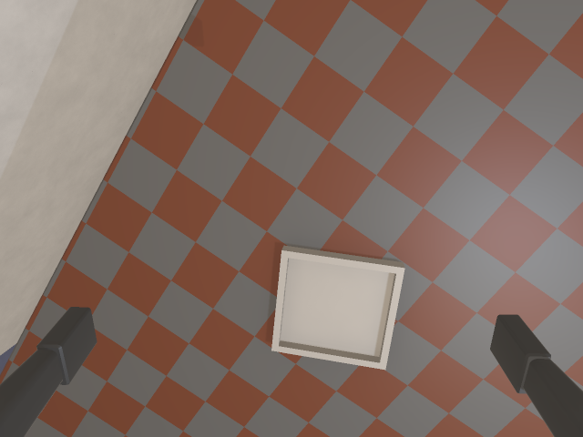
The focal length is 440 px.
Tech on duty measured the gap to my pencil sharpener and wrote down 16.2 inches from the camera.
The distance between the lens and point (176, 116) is 13.6 inches.
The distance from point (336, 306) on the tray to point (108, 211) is 8.3 inches.
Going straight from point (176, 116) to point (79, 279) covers 7 inches.
